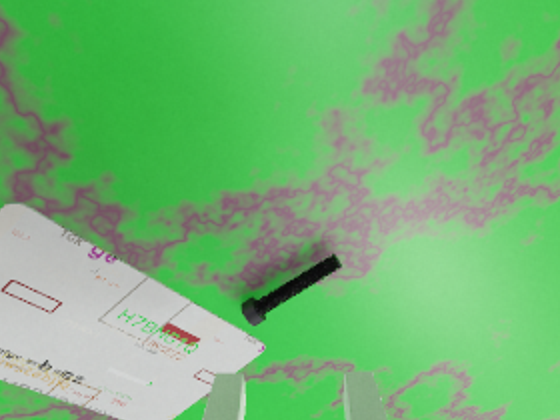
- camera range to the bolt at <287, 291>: 14.1 cm
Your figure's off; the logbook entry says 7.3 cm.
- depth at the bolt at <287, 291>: 7.3 cm
